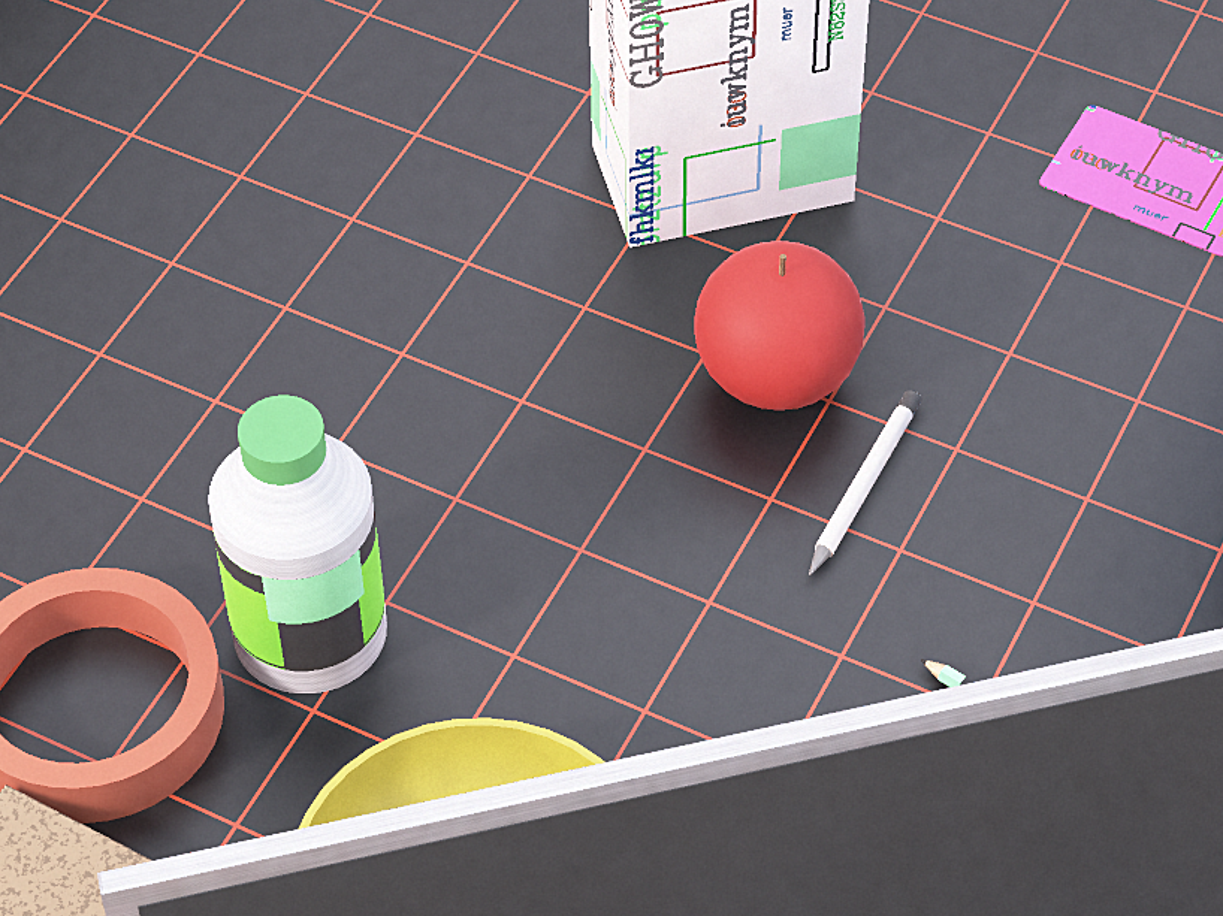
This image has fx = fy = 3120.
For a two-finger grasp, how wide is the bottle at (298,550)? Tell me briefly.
Around 5.7 cm, I'd say.

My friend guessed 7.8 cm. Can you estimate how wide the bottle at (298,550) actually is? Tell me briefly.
5.7 cm wide.

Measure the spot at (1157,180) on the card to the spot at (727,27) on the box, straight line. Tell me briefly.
It comes to 22.1 cm.

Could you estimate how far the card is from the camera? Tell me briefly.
The camera is 132.4 cm from the card.

